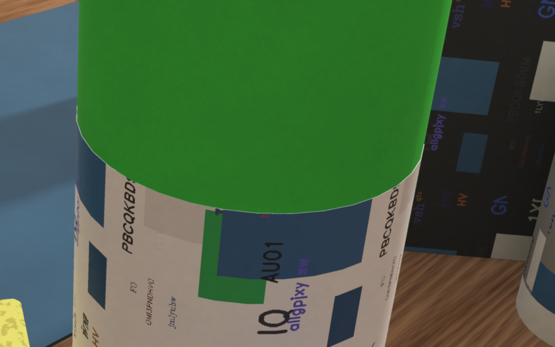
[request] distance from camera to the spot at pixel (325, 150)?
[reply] 25.1 centimeters
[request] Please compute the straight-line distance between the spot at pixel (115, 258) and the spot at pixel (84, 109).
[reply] 3.6 centimeters
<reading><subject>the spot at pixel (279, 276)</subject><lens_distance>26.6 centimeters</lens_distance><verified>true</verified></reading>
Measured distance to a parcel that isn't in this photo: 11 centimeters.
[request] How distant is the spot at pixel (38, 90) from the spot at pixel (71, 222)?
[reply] 12.8 centimeters
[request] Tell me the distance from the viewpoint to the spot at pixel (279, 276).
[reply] 26.6 centimeters
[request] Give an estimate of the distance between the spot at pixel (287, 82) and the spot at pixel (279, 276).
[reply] 5 centimeters
